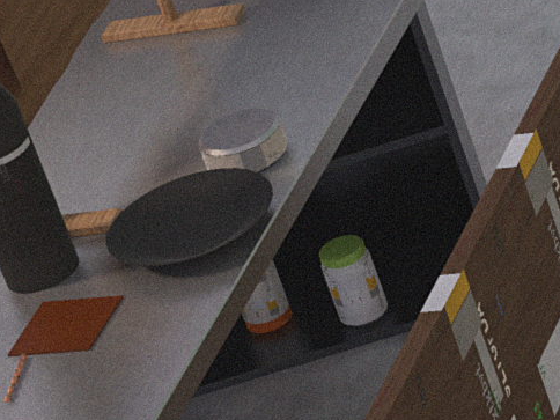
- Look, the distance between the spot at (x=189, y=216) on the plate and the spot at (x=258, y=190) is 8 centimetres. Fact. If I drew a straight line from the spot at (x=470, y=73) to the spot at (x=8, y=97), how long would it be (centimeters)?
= 231
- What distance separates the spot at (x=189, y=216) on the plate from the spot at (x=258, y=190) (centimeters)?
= 8
